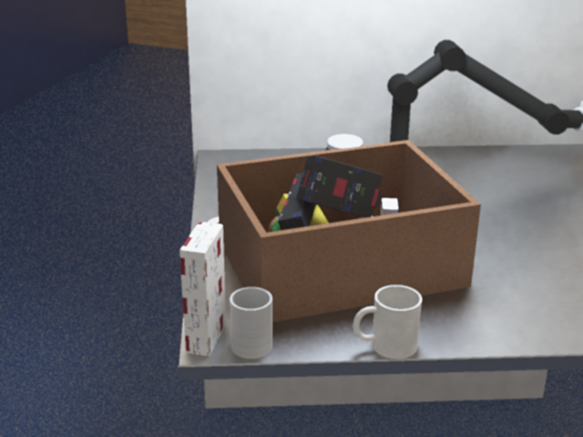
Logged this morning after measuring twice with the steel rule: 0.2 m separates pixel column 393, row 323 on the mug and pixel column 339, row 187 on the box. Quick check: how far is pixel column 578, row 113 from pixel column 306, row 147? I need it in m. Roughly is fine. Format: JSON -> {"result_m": 0.5}
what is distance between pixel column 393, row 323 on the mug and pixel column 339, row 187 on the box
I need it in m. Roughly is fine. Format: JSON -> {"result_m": 0.2}
